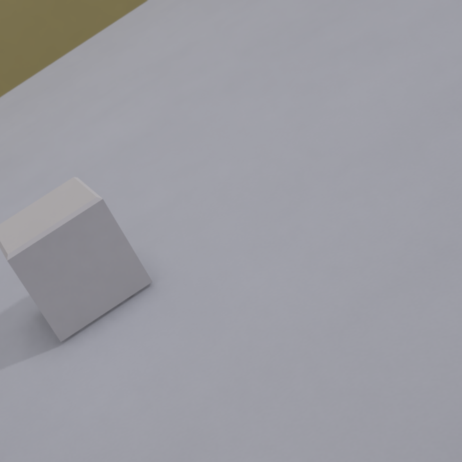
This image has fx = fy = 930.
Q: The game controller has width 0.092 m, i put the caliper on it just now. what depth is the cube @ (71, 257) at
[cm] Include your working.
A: True span ≈ 2.8 cm
Opposite edges: (25, 287), (119, 227)
Span in pixels = √((119 − 25)² + (287 − 227)²) = 112 px
Depth = focal length × true span ÷ span in pixels = 930 × 2.8 ÷ 112 = 23.2 cm
